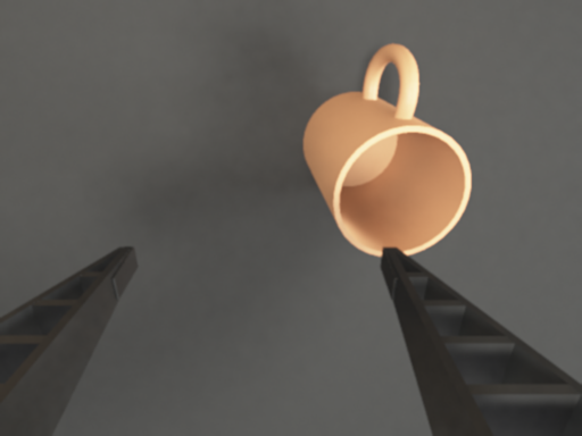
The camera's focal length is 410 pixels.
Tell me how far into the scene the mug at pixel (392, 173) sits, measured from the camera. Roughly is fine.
That's 33 cm.
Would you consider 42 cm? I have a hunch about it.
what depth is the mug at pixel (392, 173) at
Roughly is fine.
Looks like 33 cm.
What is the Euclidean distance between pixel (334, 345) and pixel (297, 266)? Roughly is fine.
11 cm
